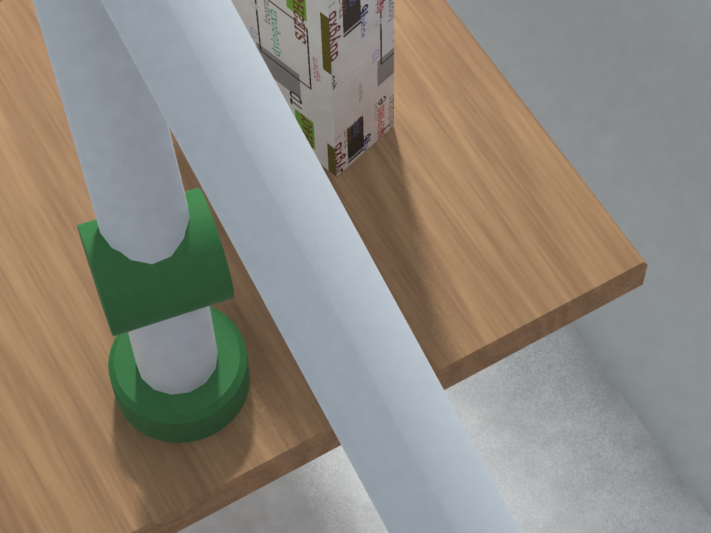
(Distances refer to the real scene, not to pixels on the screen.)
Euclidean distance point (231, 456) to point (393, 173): 0.226m
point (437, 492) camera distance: 0.737m
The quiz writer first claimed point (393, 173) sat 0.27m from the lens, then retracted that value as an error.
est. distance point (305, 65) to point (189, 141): 0.38m
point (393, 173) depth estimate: 1.21m
